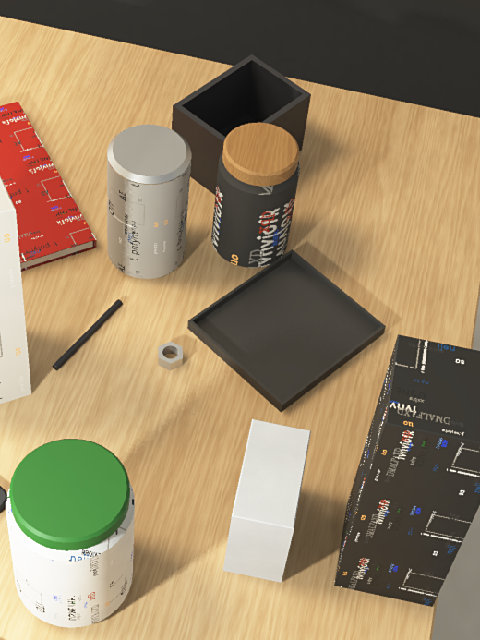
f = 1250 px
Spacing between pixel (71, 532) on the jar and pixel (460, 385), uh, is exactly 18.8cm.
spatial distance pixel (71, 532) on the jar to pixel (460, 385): 18.8cm
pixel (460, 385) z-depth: 55.7cm
